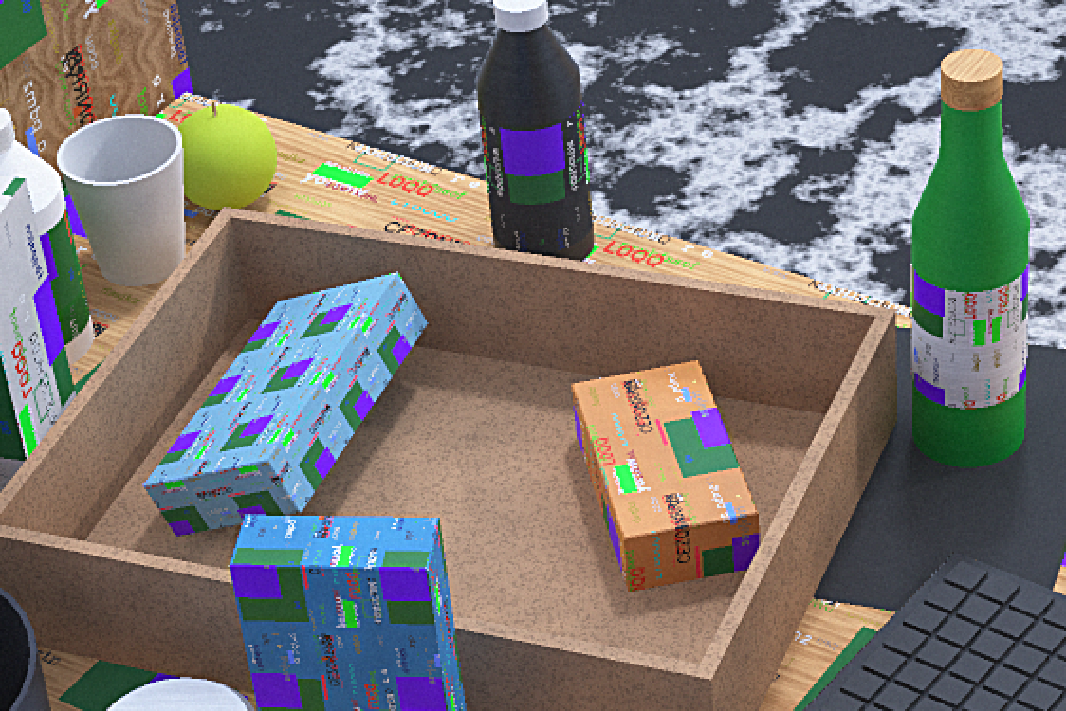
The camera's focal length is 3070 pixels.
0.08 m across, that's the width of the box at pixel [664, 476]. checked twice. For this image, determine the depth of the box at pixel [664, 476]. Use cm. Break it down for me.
Real size = 8.0 cm (from the question)
Endpoints: (598, 496), (733, 451)
Apparent size = sqrt((733 - 598)**2 + (496 - 451)**2) = 142 px
Depth = focal length * real size / apparent size = 3070 * 8.0 / 142 = 173.0 cm
